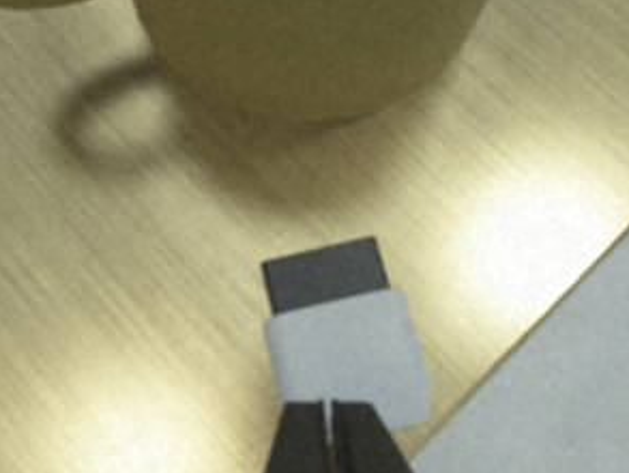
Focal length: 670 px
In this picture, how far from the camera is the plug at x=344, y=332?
12.9 cm

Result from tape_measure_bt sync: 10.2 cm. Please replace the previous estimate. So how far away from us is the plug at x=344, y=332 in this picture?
10.2 cm

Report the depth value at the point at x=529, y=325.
11.2 cm

